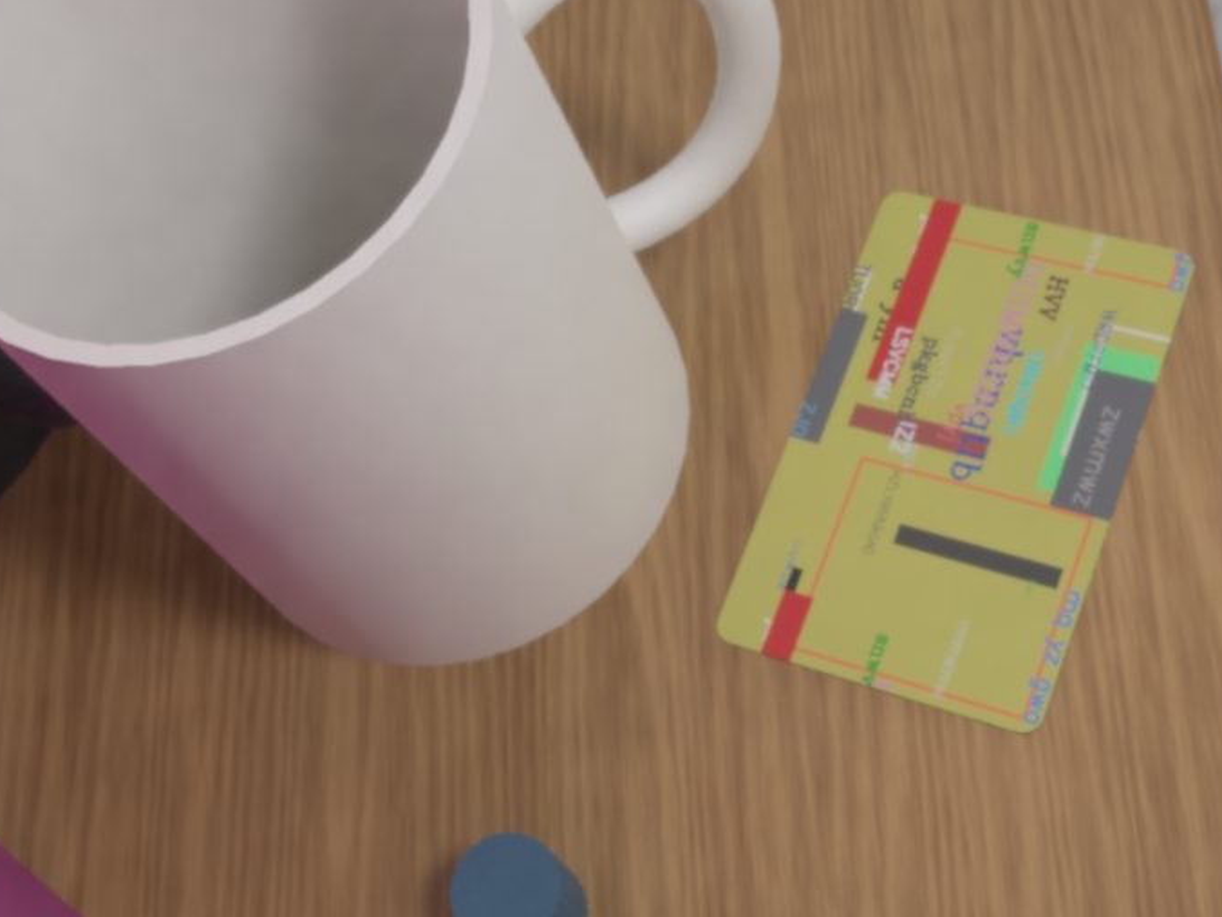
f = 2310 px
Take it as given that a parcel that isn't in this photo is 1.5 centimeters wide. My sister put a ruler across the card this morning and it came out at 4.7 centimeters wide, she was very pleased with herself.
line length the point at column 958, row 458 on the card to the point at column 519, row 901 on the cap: 8.8 centimeters.
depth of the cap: 30.5 centimeters.
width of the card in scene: 4.7 centimeters.
